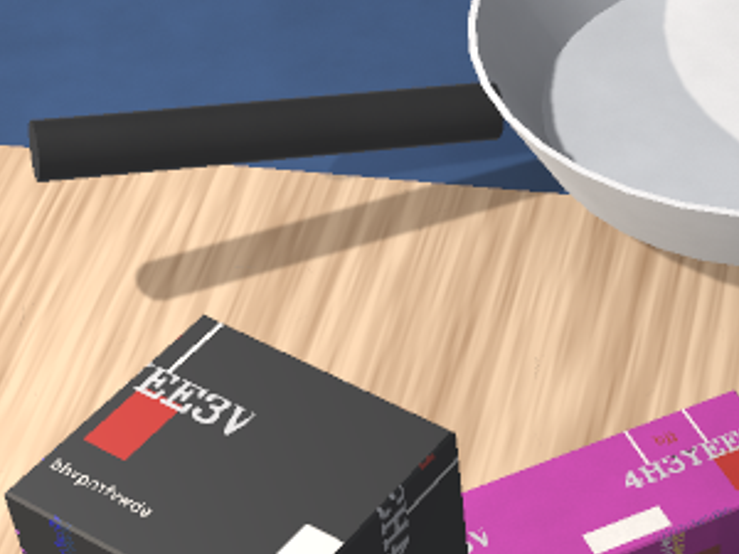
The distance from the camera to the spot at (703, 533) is 26.4 in.
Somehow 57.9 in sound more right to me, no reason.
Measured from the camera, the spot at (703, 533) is 26.4 in away.
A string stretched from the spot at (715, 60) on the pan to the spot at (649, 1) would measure 2 in.
